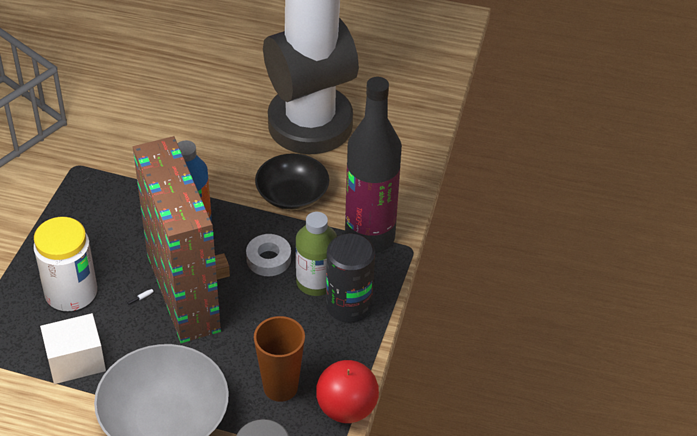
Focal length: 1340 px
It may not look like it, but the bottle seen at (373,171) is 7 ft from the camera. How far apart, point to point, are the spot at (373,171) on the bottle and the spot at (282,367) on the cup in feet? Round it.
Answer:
Approx. 1 ft
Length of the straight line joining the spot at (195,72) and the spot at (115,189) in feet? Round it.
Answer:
Approx. 1 ft
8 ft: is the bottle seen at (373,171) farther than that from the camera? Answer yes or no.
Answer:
No
